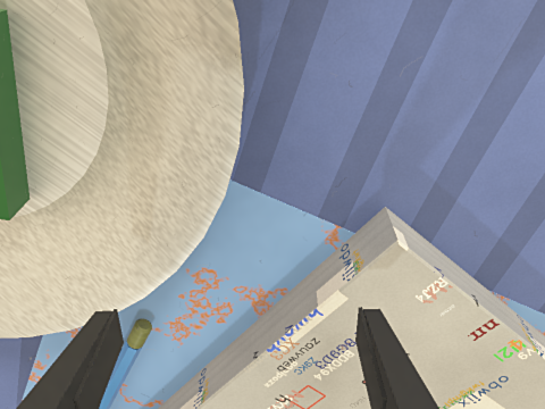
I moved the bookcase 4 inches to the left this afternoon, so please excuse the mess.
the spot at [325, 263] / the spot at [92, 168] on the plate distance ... 3.4 inches
